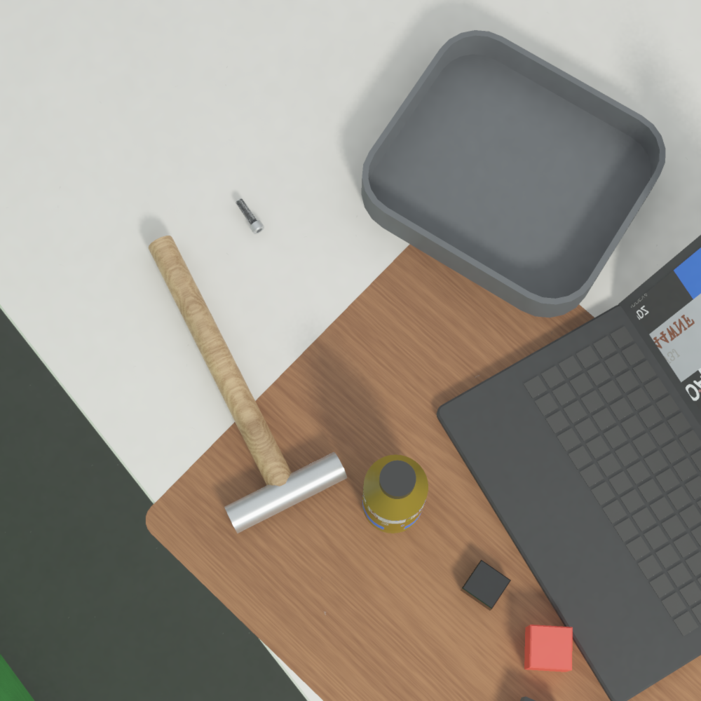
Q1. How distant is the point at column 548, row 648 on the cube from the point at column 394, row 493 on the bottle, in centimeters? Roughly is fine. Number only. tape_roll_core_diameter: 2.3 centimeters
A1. 20

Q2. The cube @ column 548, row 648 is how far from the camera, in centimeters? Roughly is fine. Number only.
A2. 117

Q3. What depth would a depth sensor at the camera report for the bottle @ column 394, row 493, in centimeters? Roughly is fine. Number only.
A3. 111

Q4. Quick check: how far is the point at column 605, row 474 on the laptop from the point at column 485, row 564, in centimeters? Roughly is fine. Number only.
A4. 14

